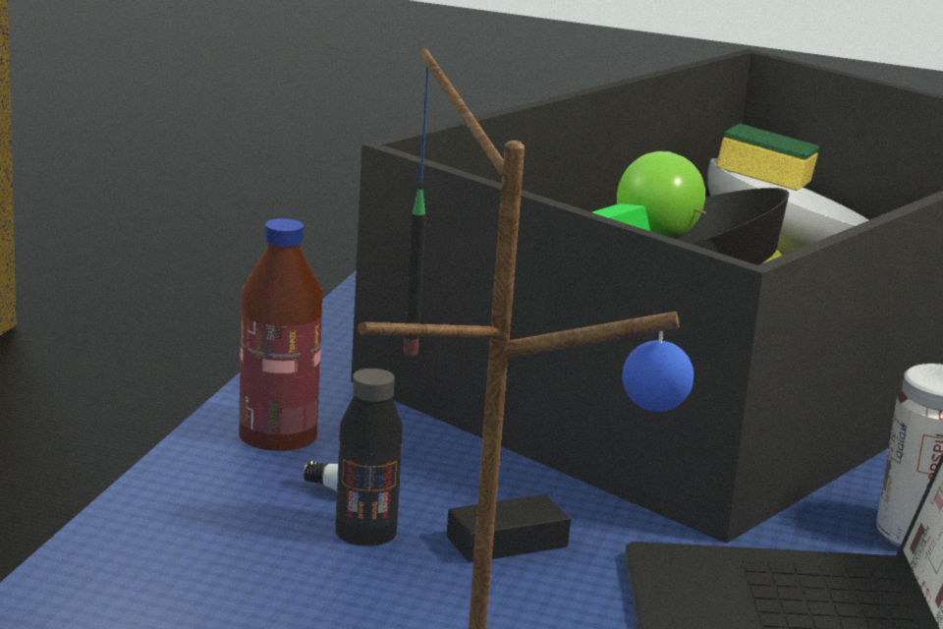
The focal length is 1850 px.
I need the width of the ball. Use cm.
3.8
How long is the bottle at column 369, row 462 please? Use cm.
13.3
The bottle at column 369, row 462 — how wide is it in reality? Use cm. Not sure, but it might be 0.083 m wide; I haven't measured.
4.5
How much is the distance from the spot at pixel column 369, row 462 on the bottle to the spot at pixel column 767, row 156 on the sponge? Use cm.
65.5
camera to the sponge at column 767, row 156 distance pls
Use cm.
182.1
